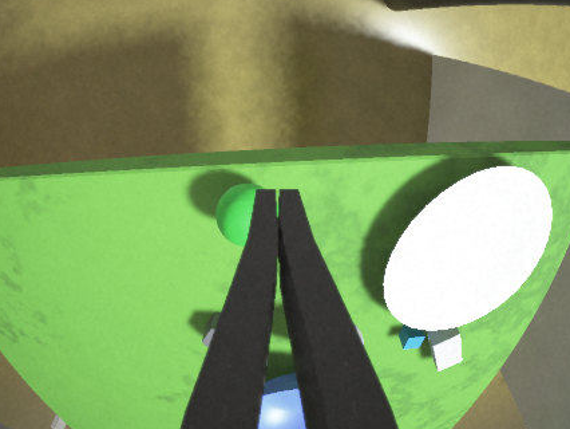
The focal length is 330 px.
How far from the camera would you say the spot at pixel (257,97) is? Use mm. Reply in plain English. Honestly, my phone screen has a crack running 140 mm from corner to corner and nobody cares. Along the camera's viewing axis, the spot at pixel (257,97) is 1018 mm out.
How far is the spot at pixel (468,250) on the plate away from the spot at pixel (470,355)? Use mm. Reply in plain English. In the real scene, the spot at pixel (468,250) on the plate and the spot at pixel (470,355) are separated by 193 mm, point to point.
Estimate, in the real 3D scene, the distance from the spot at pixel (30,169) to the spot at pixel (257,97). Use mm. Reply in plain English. The spot at pixel (30,169) and the spot at pixel (257,97) are 876 mm apart.
